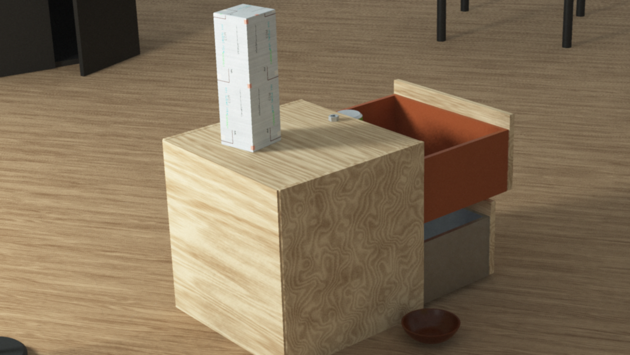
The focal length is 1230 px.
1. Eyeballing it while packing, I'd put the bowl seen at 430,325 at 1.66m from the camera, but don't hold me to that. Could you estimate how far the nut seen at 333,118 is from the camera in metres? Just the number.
2.14
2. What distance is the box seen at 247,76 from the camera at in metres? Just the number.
1.96
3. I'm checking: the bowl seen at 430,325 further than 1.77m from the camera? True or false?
true
